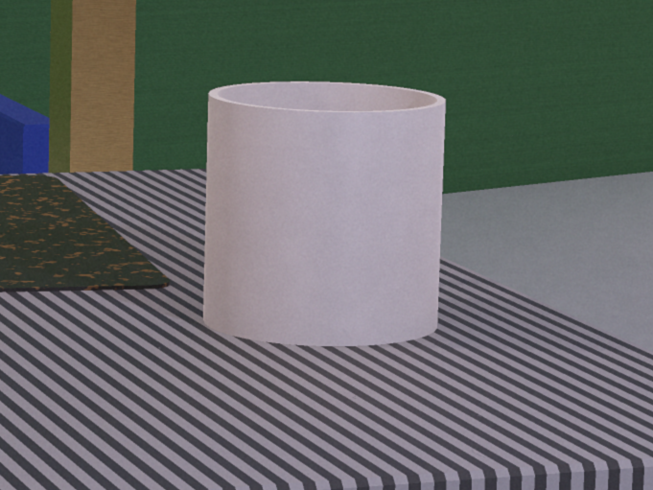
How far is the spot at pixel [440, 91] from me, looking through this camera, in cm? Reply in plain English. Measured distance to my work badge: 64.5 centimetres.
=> Roughly 583.2 centimetres from the viewpoint.
